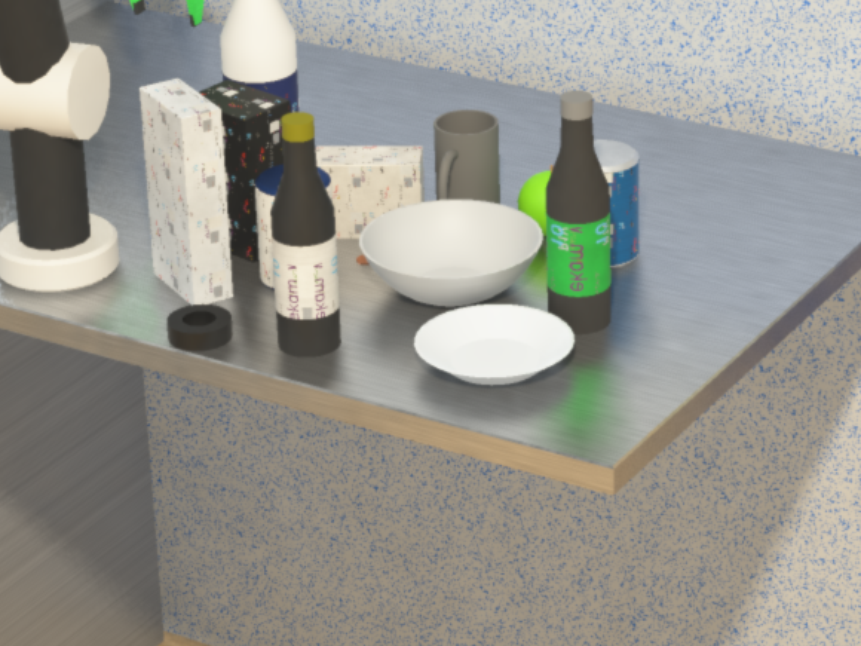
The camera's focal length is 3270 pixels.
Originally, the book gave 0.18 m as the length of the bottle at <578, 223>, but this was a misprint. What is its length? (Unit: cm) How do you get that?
Distance ≈ 304.8 cm
Opposite edges: (578, 91), (578, 333)
Size in pixels = 333 - 91 = 242 px
Physical size = distance · size in pixels / focal length = 304.8 · 242 / 3270 = 22.6 cm
